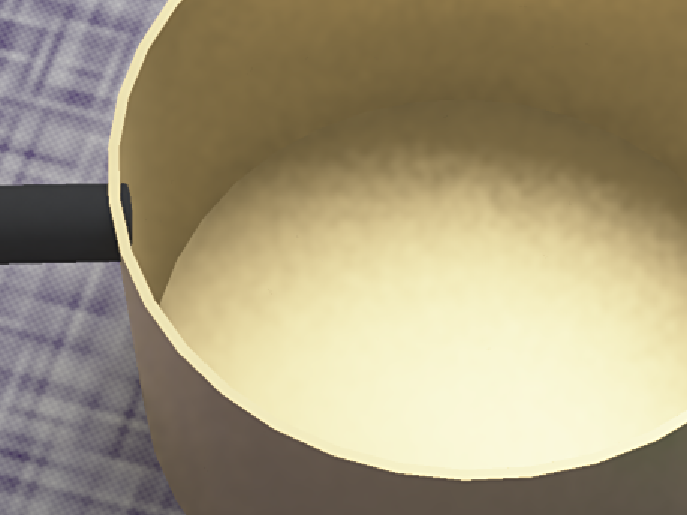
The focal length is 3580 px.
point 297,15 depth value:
107 centimetres
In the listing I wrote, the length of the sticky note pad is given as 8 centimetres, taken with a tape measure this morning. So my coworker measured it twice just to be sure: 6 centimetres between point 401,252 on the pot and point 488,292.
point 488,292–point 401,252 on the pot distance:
6 centimetres
